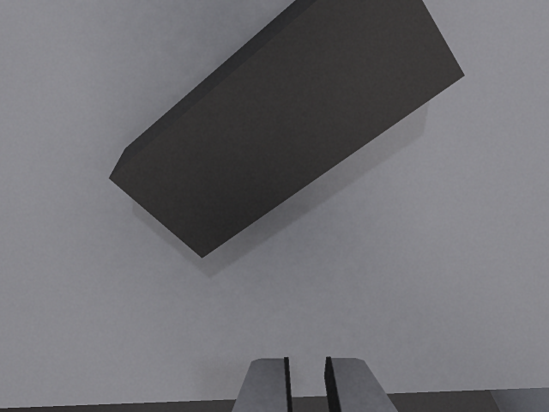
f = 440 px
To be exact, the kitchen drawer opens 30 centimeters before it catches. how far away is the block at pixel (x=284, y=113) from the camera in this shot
about 18 centimeters
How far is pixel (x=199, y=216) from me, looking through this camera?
about 20.5 centimeters
